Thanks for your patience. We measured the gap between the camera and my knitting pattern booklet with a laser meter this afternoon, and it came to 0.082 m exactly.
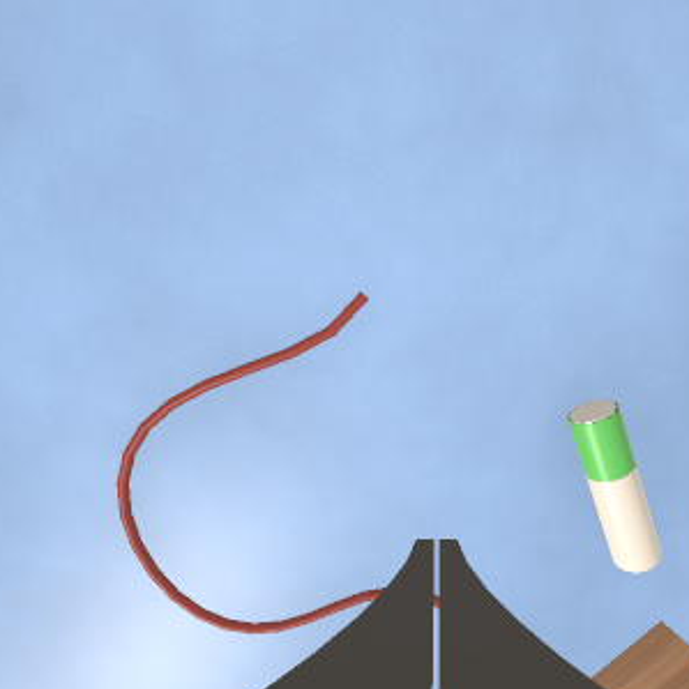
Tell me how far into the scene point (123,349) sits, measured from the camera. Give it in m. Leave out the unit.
0.159
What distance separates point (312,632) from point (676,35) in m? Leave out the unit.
0.202
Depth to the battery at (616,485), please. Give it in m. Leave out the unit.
0.129
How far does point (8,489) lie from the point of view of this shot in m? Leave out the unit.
0.177
